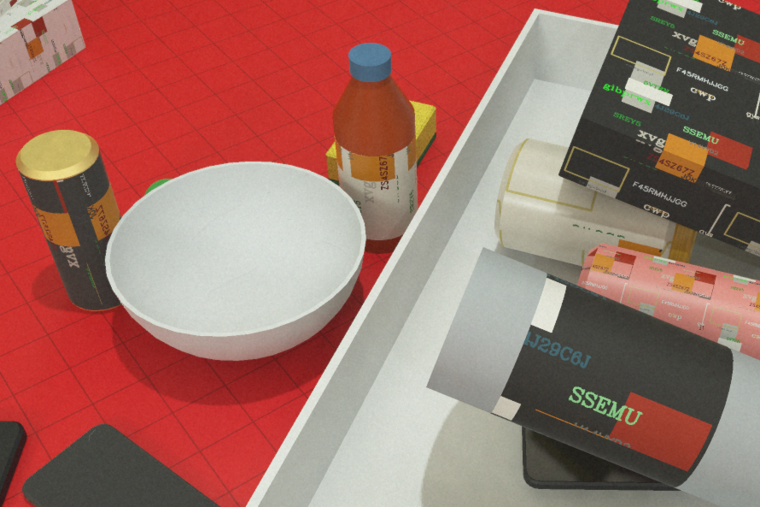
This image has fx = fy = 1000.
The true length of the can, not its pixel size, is 137 millimetres.
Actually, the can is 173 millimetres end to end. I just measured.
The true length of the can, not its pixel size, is 173 millimetres.
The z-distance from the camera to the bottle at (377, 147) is 917 millimetres.
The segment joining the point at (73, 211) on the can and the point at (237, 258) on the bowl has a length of 174 millimetres.
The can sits 852 millimetres from the camera.
